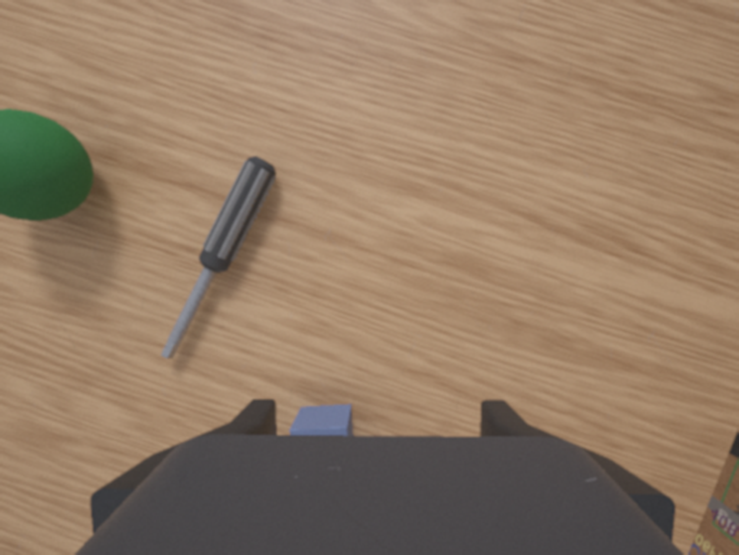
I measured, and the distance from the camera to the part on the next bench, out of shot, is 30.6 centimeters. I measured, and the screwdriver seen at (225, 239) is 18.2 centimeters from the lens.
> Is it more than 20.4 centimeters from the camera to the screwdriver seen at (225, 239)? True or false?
false
